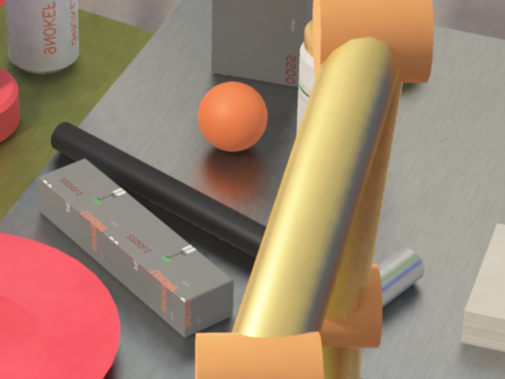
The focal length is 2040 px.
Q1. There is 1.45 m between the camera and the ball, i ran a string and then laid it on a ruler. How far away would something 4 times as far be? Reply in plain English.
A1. That comes to 5.8 m.

